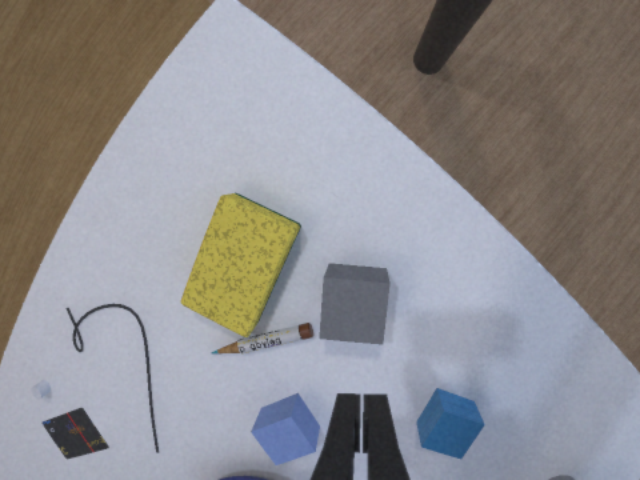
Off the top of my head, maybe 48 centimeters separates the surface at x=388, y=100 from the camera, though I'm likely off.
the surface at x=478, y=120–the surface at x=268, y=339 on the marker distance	102.7 centimeters.
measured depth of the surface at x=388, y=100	114.3 centimeters.
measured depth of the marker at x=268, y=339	32.9 centimeters.
